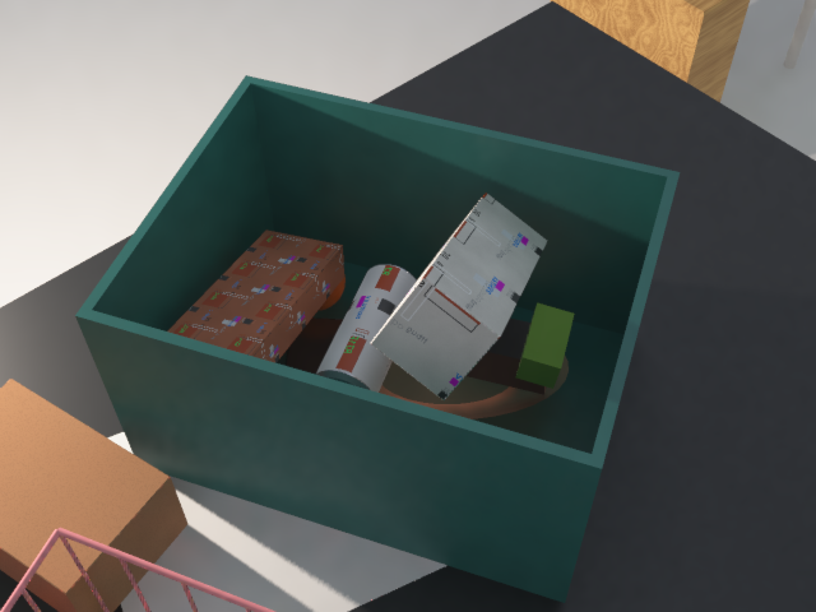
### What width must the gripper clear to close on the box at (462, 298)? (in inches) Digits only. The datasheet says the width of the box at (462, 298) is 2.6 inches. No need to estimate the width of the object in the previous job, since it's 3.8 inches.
2.6

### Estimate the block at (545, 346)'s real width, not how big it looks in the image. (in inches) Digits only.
1.2

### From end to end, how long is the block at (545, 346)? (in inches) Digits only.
2.4

